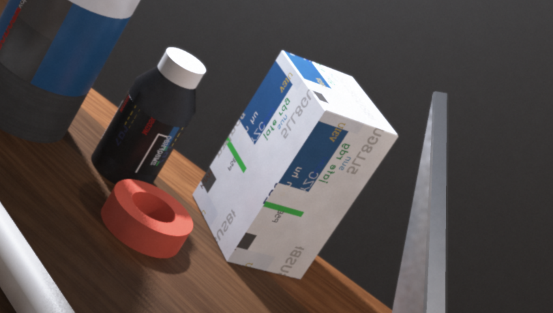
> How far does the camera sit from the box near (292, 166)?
77.1 centimeters
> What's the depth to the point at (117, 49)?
117.8 centimeters
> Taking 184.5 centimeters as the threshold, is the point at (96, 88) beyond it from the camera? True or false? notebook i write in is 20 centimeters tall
False
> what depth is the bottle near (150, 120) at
78.7 centimeters
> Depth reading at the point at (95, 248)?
72.4 centimeters
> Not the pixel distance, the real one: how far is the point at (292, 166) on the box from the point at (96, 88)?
47.2 centimeters
